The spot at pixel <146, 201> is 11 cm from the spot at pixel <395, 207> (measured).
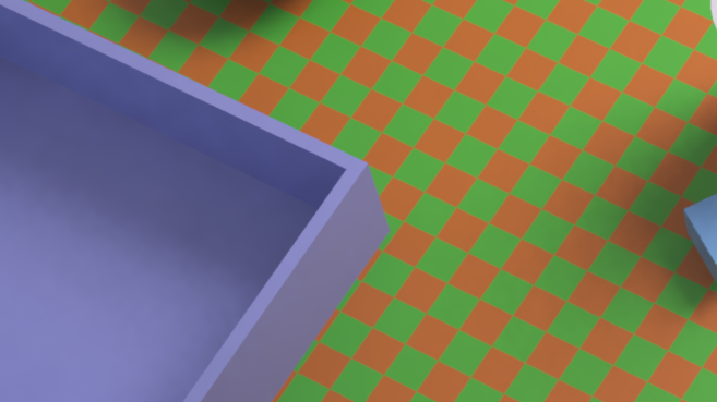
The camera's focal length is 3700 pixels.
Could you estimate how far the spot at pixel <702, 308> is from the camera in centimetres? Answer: 154 cm.
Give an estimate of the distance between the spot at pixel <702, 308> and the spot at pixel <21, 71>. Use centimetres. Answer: 33 cm.
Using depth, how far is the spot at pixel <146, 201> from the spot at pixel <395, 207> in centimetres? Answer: 11 cm.
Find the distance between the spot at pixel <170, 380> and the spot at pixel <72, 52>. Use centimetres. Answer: 15 cm.
